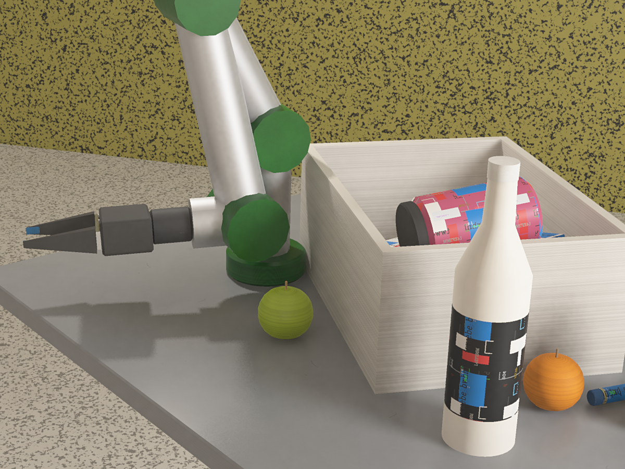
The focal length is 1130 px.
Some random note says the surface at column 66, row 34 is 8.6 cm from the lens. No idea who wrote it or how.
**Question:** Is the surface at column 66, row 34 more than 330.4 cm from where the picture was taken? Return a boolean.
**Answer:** True

